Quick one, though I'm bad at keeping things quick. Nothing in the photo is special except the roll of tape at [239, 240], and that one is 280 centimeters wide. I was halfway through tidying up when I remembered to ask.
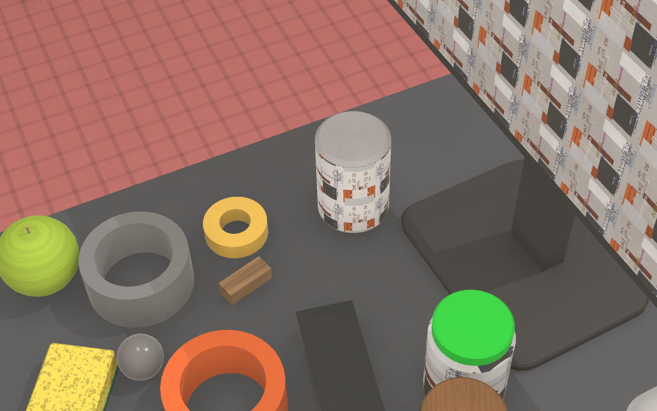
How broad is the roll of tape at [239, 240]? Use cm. That 280 centimeters doesn't fit this picture. I'd estimate 6 centimeters.
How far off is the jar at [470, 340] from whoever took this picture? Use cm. The camera is 90 centimeters from the jar at [470, 340].
